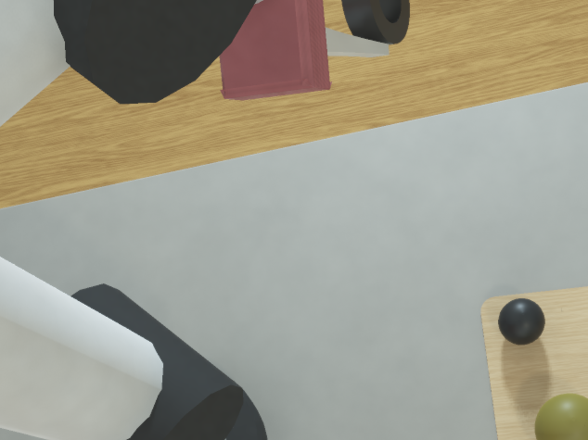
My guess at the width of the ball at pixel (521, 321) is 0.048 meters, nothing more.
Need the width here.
0.039 meters
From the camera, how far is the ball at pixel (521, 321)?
0.914 meters
